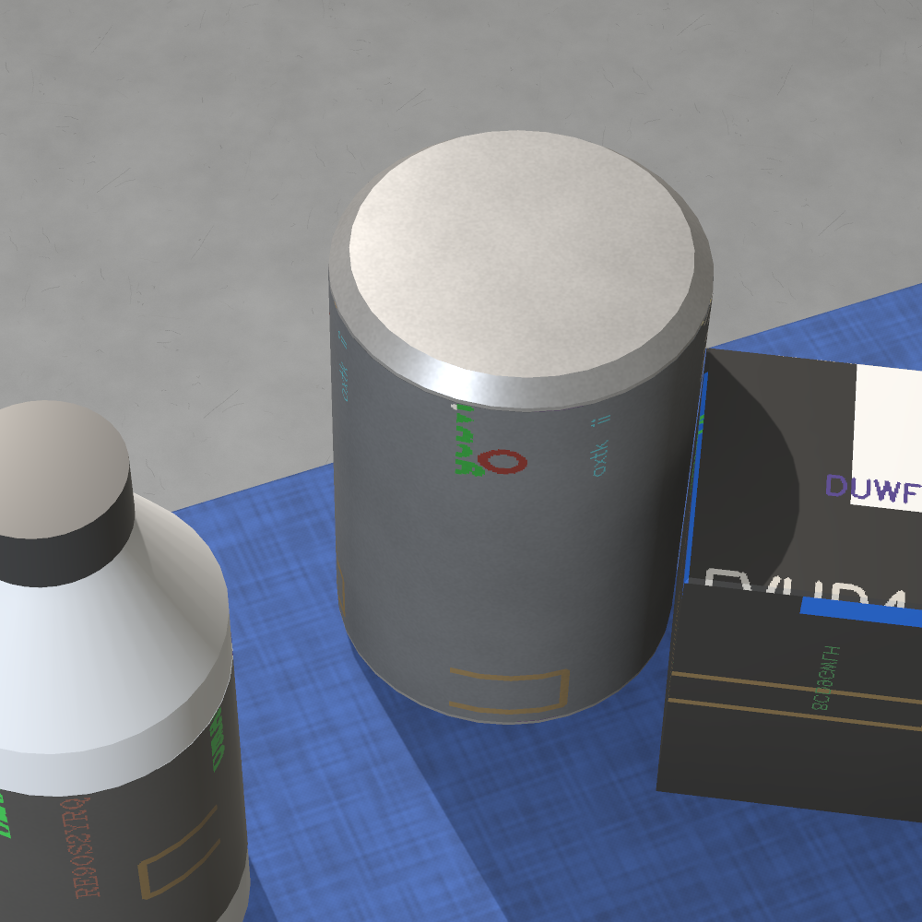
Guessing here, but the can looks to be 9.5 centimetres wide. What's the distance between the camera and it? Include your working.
Physical size ≈ 7.2 cm
Edges: (333, 427), (694, 427)
Size in the image = 694 − 333 = 361 px
Focal length ≈ 2680 px
Distance from the camera = focal length × physical size ÷ size in the image = 2680 × 7.2 ÷ 361 = 53.5 cm
